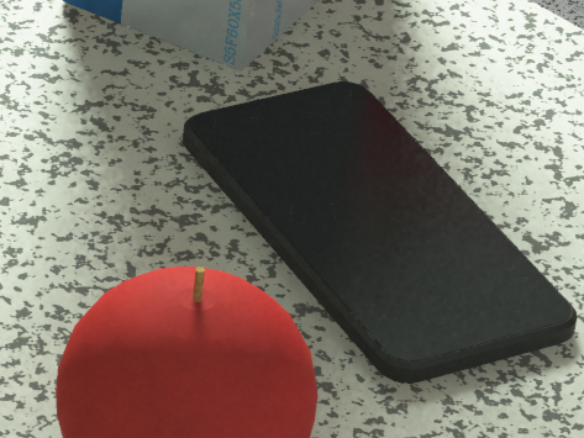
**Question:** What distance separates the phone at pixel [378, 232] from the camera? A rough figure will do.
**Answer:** 118 cm

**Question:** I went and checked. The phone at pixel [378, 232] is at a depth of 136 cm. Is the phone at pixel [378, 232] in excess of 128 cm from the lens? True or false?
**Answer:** true

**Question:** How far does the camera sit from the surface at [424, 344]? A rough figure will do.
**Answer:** 131 cm

